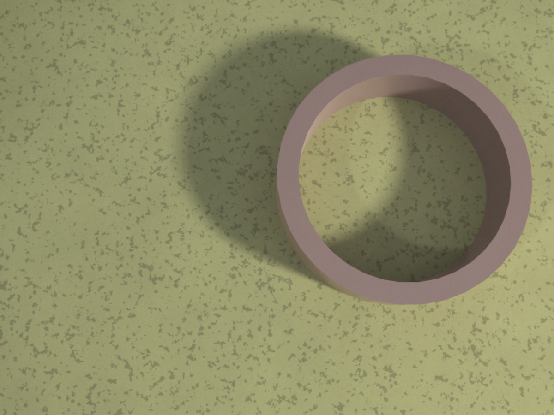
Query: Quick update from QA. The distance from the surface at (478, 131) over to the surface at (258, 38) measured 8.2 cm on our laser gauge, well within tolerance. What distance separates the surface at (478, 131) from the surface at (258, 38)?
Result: 8.2 cm.
